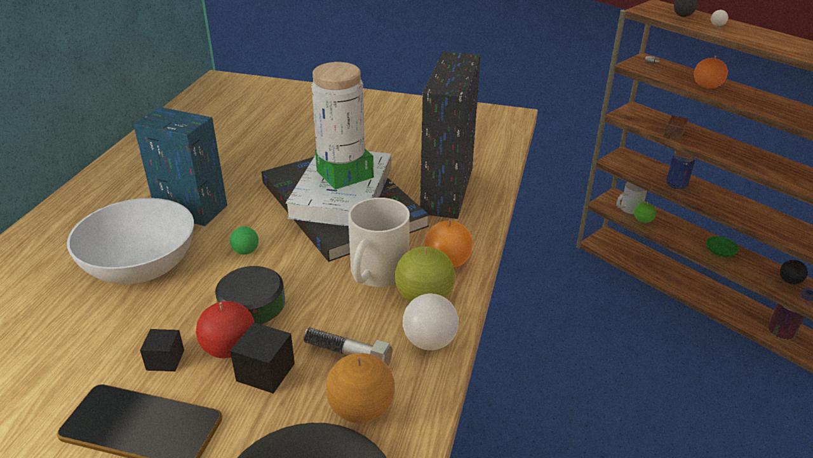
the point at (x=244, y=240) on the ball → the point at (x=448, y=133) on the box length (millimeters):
323
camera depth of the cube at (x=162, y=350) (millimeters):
781
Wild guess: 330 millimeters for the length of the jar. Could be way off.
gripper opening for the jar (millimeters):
70
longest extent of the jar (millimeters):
142
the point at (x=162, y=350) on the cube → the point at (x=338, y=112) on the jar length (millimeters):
393
